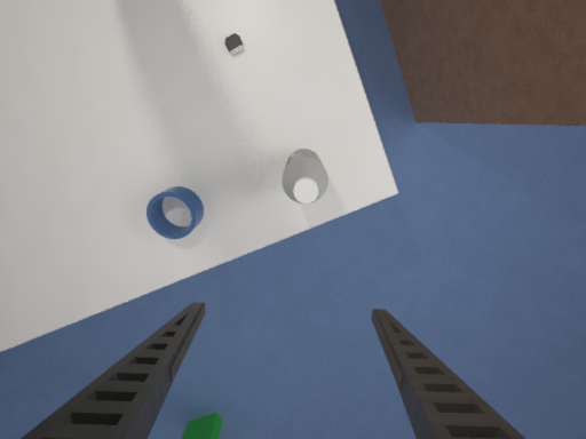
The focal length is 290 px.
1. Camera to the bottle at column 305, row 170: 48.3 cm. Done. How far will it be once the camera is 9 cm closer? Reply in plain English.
That would be 39.3 cm.
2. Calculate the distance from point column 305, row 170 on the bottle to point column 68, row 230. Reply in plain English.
Measured point to point, point column 305, row 170 on the bottle and point column 68, row 230 are 67.5 cm apart.
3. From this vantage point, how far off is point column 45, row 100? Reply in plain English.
The z-distance from the camera to point column 45, row 100 is 66.1 cm.
